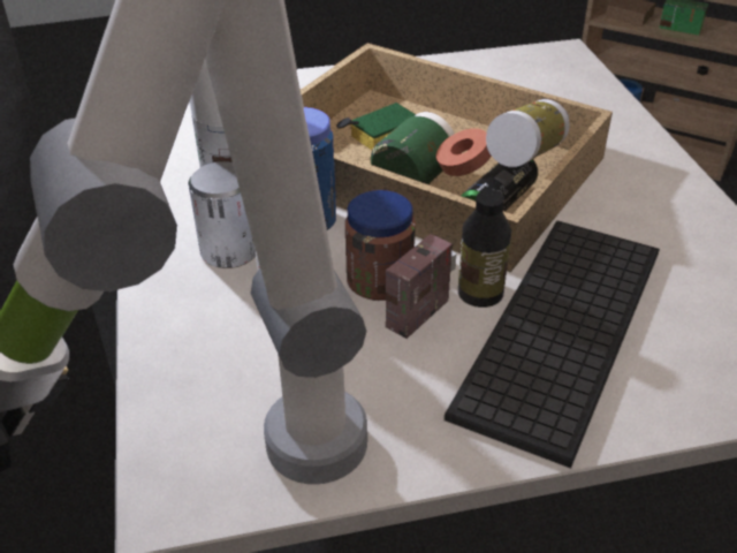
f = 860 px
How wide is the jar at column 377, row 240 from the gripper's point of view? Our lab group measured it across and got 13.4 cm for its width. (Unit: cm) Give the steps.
Actual size ≈ 13.4 cm, as given
Answer: 13.4 cm
